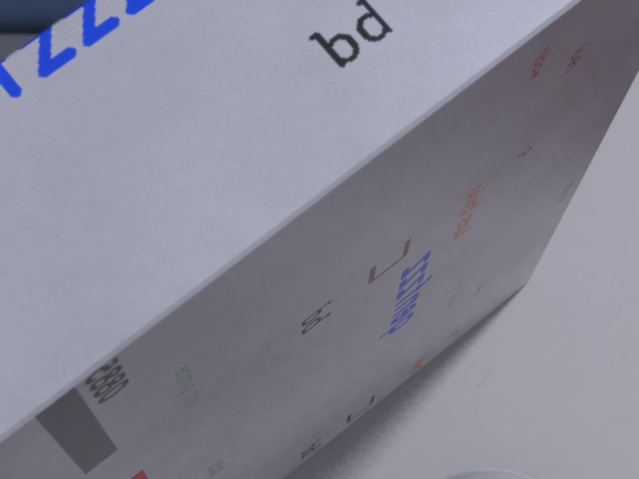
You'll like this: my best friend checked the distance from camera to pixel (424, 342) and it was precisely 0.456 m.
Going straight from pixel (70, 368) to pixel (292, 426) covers 0.183 m.
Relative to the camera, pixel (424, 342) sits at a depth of 0.456 m.
